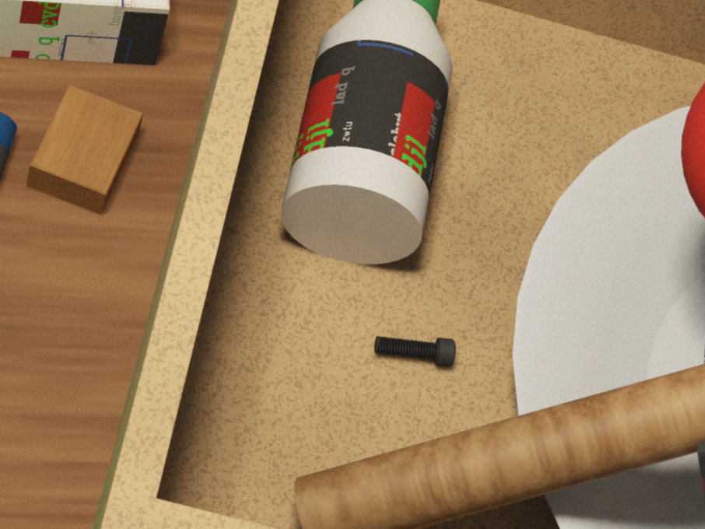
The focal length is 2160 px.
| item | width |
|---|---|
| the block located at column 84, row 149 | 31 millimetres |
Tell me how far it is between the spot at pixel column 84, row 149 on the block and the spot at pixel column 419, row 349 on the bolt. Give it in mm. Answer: About 142 millimetres
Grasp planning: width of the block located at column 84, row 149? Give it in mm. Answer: 31 millimetres
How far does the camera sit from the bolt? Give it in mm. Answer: About 783 millimetres
